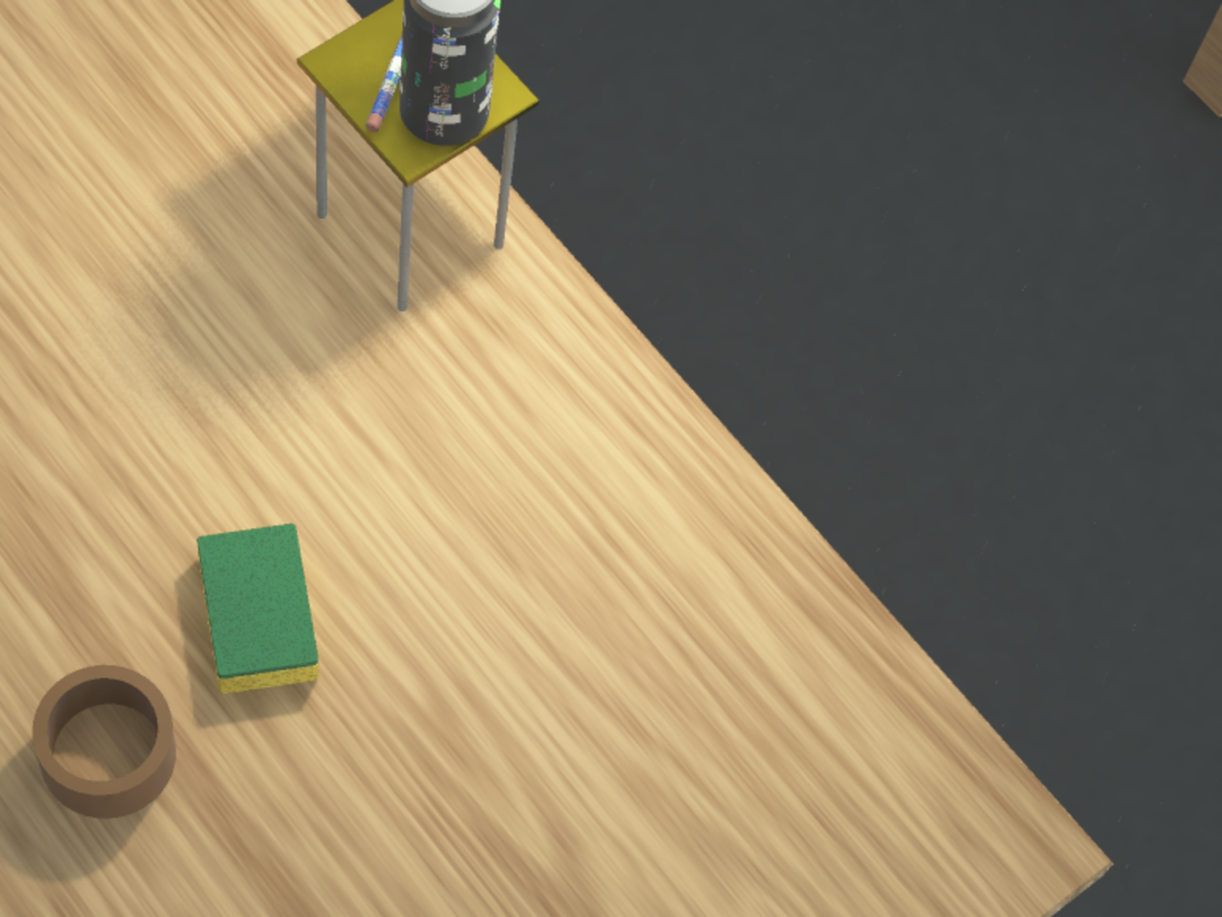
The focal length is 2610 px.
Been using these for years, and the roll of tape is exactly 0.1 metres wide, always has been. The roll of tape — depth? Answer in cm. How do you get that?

Actual size = 10.0 cm (from the question)
Opposite edges: (38, 761), (172, 721)
Apparent size = sqrt((172 - 38)^2 + (761 - 721)^2) = 140 px
Depth = focal length * actual size / apparent size = 2610 * 10.0 / 140 = 186.4 cm
